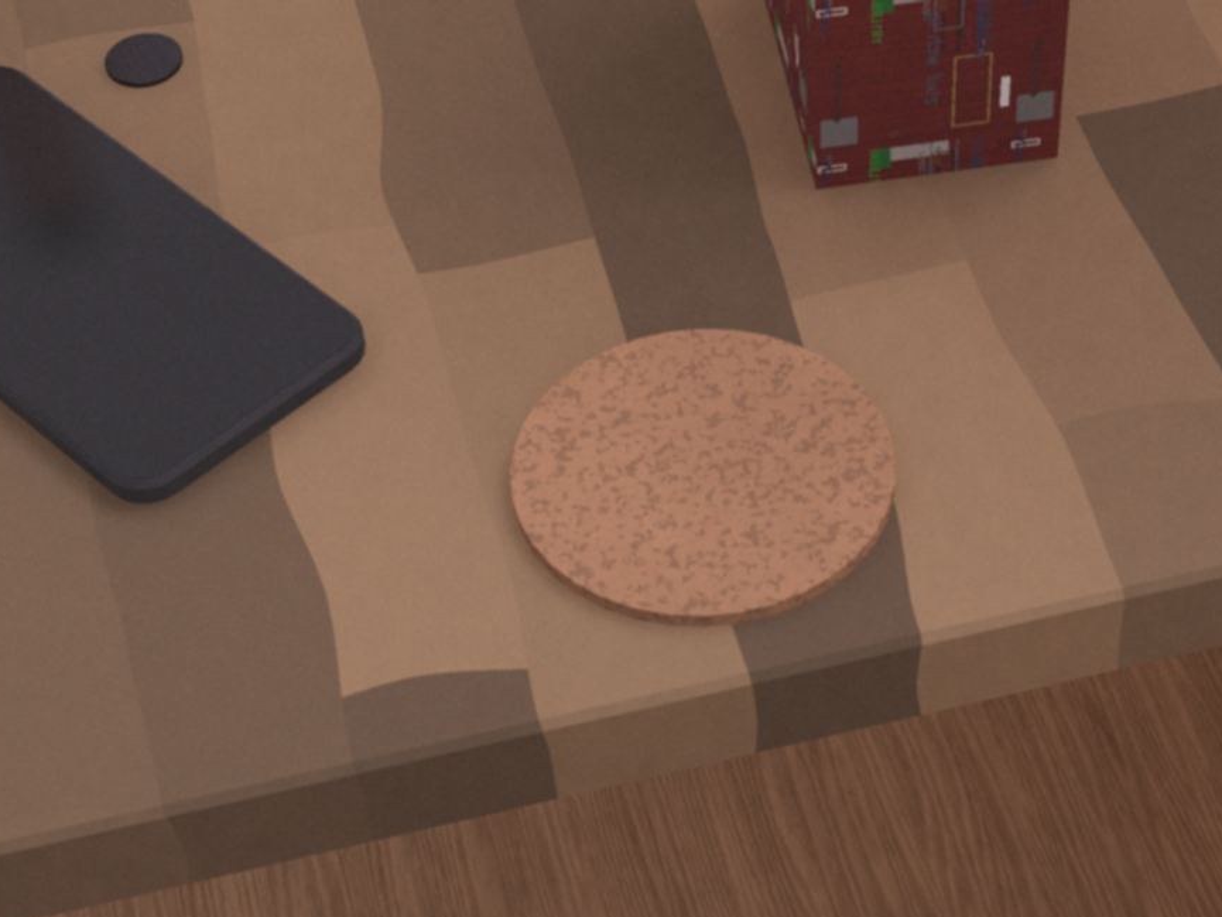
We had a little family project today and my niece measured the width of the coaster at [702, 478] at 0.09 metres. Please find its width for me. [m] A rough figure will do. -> 0.09 metres
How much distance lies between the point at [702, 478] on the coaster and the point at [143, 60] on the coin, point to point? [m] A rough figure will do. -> Approximately 0.22 metres
